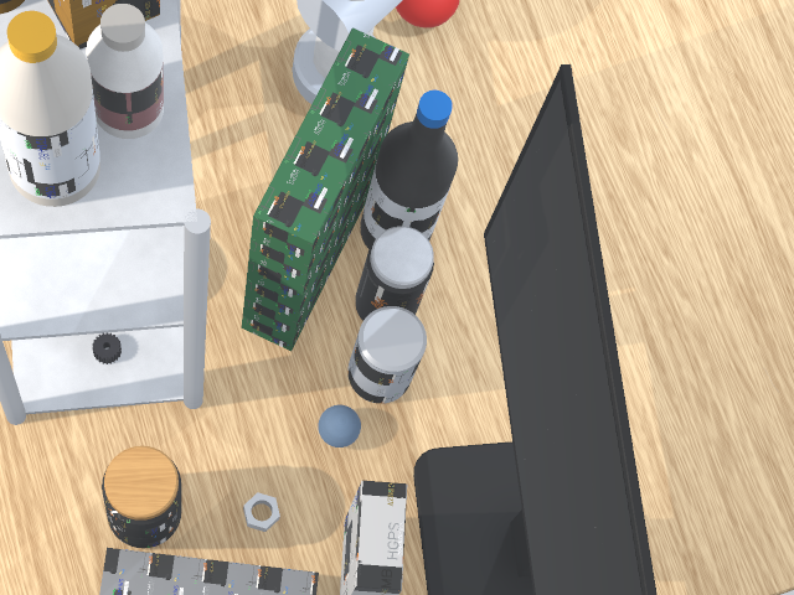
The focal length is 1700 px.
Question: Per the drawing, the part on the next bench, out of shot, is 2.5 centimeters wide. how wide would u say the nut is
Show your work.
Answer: Depth ~ 166.4 cm
Opposite edges: (245, 516), (277, 508)
Size in the image = sqrt((277 - 245)**2 + (516 - 508)**2) = 33 px
Actual size = depth * size in the image / focal length = 166.4 * 33 / 1700 = 3.2 cm
